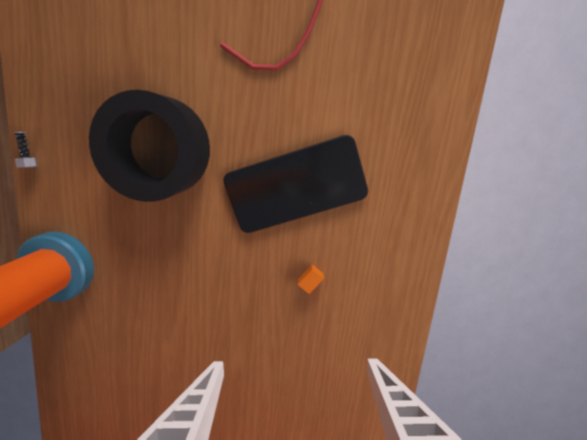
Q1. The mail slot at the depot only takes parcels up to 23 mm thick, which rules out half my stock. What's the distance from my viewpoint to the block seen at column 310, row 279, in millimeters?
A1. Its depth is about 400 mm.

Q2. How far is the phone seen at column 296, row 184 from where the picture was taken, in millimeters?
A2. Roughly 382 mm.

